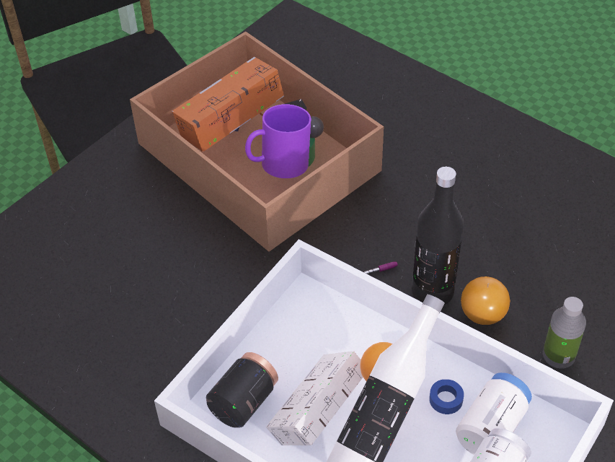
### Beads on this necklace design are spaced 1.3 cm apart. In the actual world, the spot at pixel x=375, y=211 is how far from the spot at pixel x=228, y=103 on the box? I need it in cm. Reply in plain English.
35 cm or so.

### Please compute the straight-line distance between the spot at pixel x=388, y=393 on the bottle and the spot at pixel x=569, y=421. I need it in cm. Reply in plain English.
Close to 35 cm.

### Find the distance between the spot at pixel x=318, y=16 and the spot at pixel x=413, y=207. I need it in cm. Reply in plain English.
They're about 62 cm apart.

